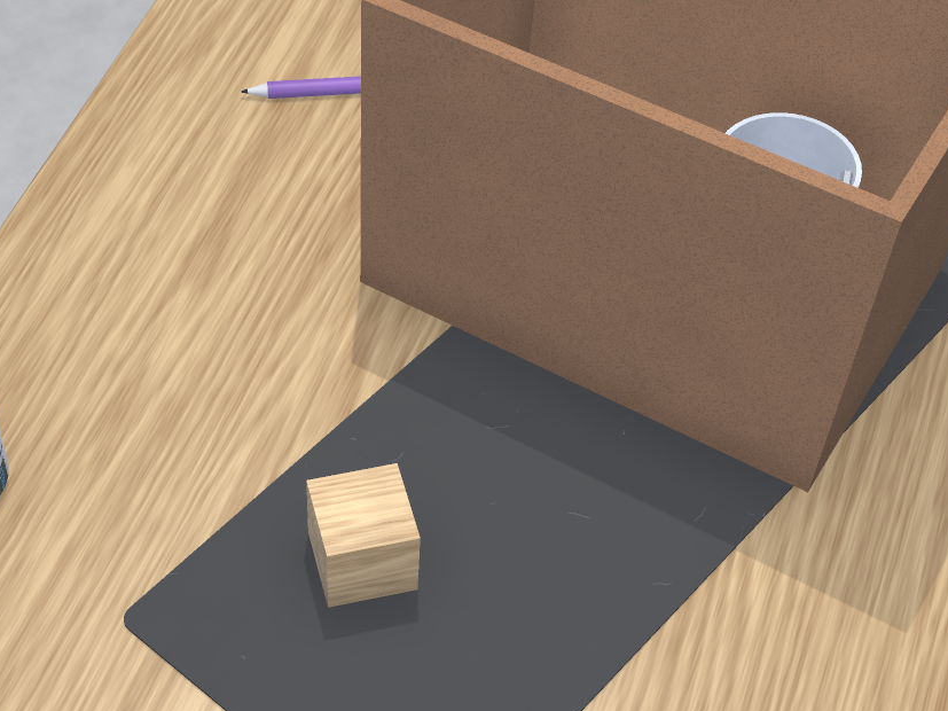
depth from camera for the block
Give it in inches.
38.2 in
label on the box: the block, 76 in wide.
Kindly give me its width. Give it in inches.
That 76 in doesn't fit this picture. I'd estimate 2.2 in.
